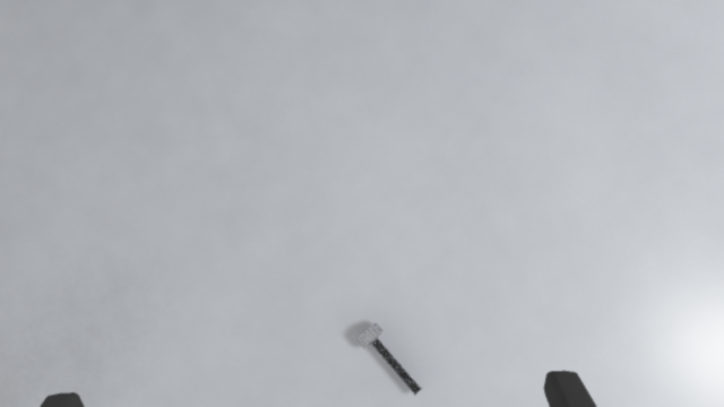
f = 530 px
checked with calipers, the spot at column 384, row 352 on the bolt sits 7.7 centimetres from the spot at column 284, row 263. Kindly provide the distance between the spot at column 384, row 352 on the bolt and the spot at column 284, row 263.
7.7 centimetres.
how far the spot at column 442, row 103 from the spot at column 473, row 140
2.9 centimetres.
